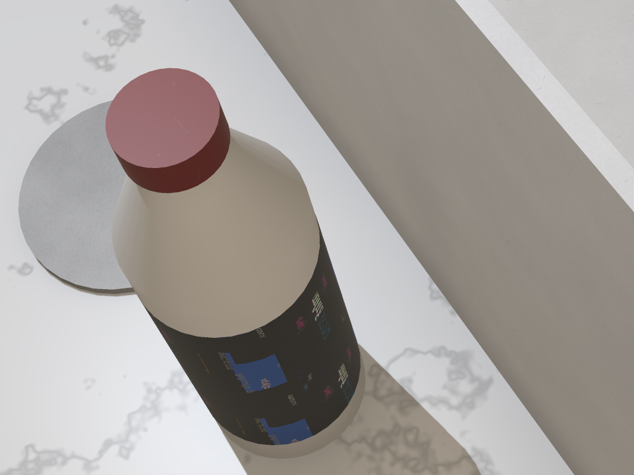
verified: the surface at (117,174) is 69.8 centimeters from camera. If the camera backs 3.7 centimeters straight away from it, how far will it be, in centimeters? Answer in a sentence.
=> That comes to 73.5 centimeters.
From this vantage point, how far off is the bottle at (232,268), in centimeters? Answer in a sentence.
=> It's 47.6 centimeters away.
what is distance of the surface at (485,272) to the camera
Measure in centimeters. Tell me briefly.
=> 54.2 centimeters.
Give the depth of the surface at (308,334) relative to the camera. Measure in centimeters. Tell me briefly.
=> 53.3 centimeters.
